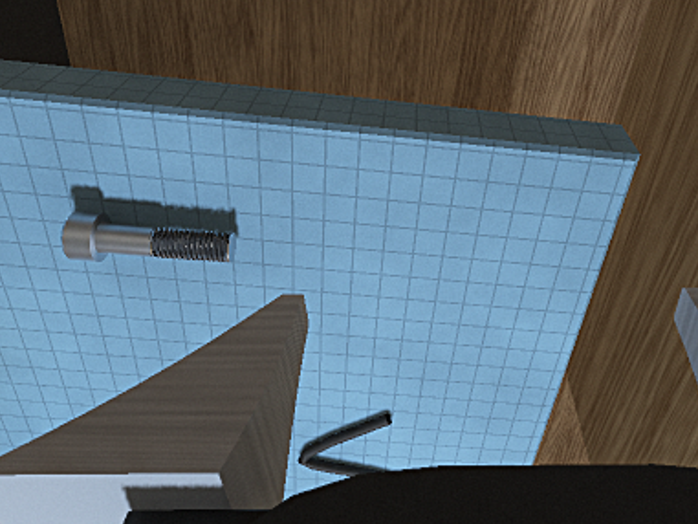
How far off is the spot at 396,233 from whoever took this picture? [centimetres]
Maybe 24.2 cm.
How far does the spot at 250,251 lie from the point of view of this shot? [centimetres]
That's 25.5 cm.
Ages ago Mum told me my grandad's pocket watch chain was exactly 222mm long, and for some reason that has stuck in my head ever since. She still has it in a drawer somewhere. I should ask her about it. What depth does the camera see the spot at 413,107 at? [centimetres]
Roughly 23.5 cm from the viewpoint.
